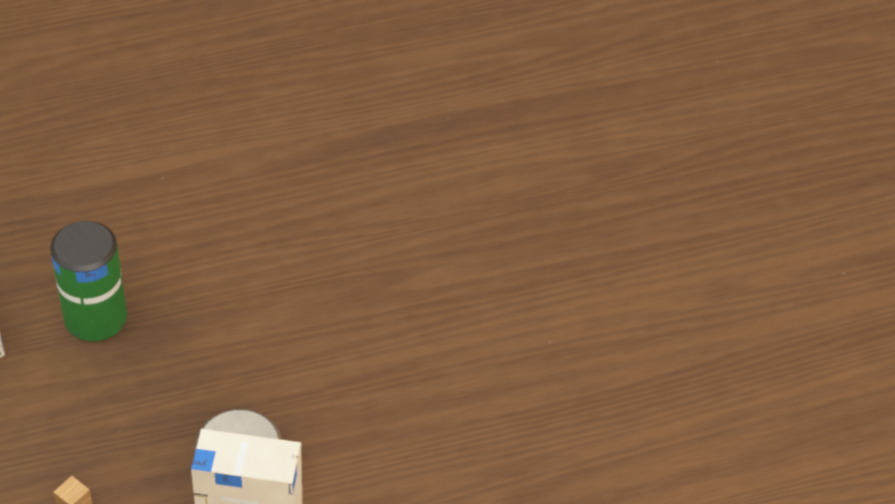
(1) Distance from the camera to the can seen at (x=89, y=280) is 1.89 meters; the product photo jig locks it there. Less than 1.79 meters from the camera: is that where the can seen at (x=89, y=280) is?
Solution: no
